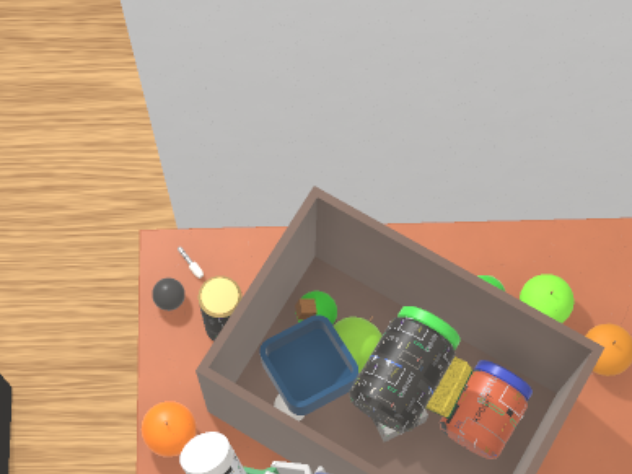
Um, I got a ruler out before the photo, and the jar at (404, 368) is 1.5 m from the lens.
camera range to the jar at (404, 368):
1.5 m
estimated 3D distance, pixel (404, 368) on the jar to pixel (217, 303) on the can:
0.26 m
